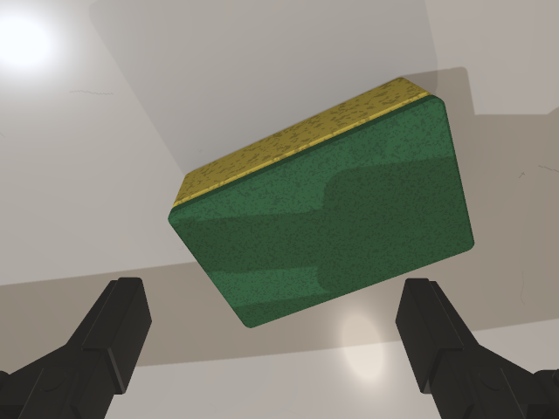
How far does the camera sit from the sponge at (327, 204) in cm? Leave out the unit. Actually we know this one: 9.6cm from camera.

9.6

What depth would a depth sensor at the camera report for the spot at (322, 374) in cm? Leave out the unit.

17.6

